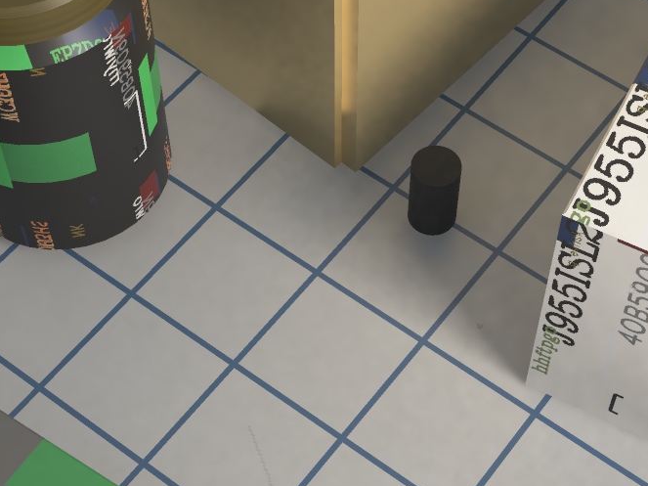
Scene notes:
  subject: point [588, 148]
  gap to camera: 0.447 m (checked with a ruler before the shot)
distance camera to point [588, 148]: 0.447 m.
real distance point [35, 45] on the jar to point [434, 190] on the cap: 0.115 m.
